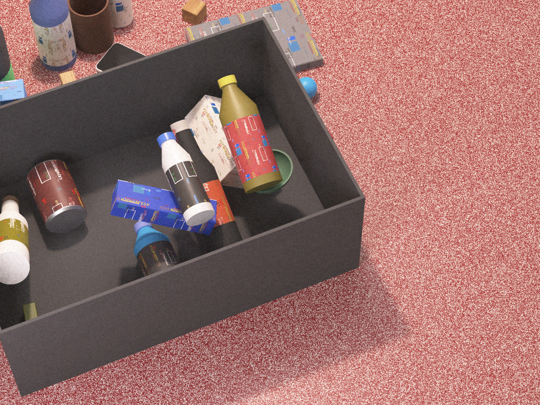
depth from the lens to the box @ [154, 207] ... 2.34 m
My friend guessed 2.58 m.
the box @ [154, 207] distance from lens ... 2.34 m
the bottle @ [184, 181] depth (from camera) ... 2.33 m
